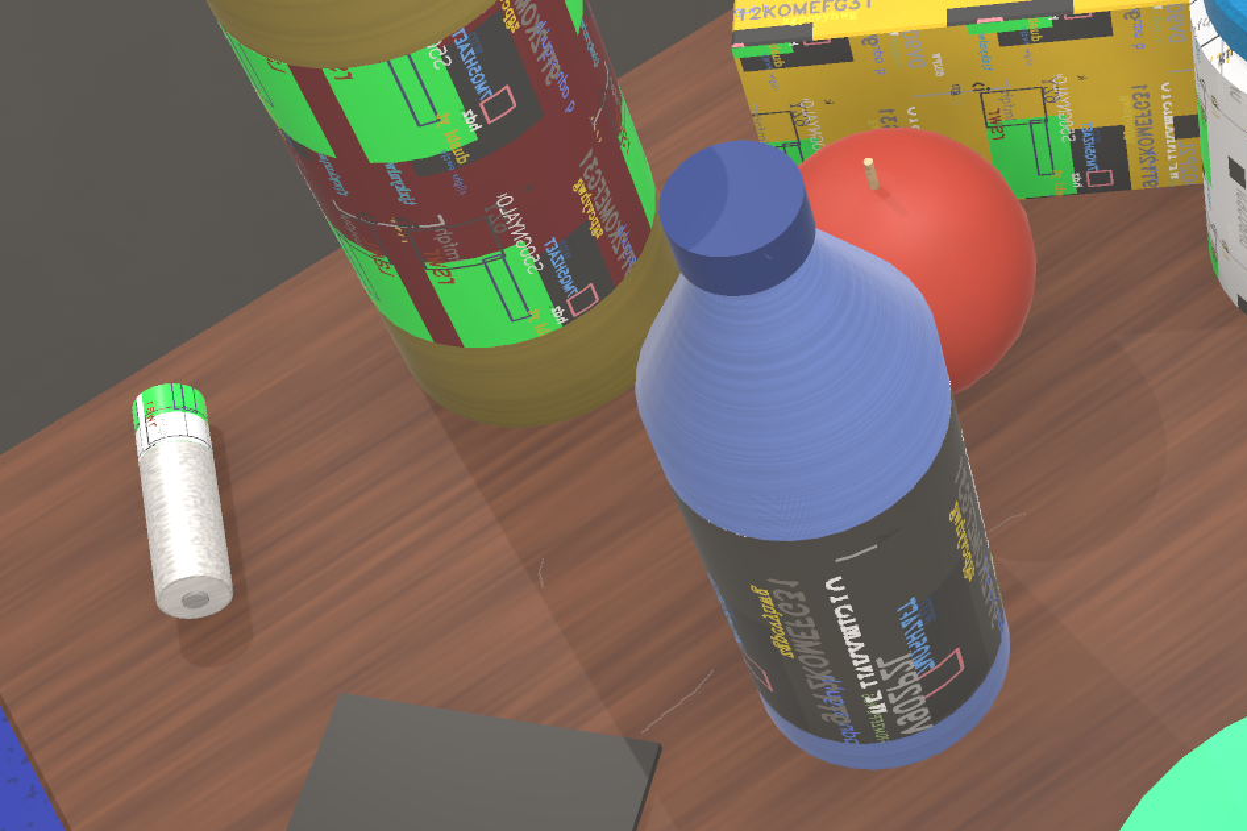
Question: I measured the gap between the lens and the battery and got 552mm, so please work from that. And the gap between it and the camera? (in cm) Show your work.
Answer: Depth: about 55.2 cm (your figure)
No estimate is needed, so the answer is 55.2 cm.
